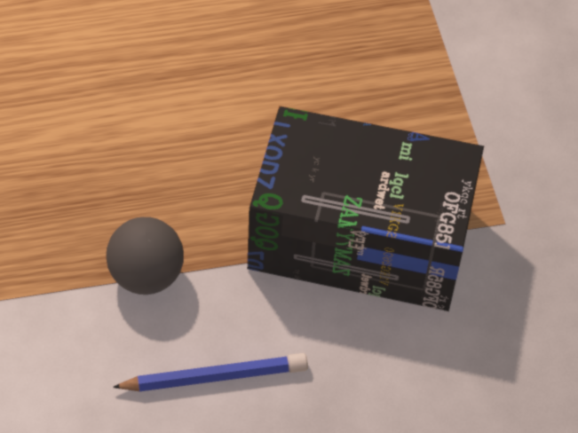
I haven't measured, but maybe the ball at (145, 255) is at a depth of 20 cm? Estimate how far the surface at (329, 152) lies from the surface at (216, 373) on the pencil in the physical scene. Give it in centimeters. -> 13 cm
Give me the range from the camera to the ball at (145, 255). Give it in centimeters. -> 86 cm
